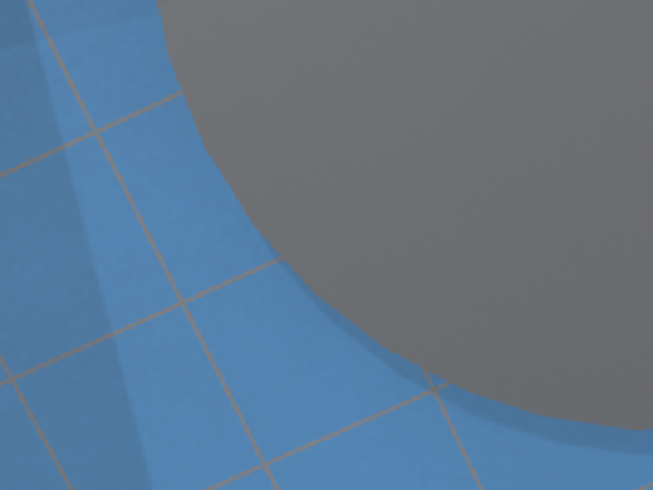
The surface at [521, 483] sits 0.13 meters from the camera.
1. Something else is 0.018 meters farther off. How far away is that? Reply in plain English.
Going by the figure you gave, it's 0.148 meters.
